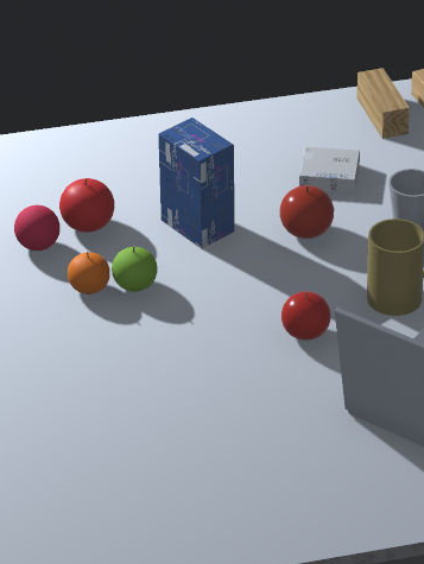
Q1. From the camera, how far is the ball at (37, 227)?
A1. About 3.5 metres.

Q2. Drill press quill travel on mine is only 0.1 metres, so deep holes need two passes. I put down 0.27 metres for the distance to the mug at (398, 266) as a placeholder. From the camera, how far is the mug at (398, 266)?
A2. About 3.36 metres.

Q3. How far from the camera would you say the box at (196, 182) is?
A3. About 3.47 metres.

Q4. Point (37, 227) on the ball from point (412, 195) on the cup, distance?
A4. About 0.54 metres.

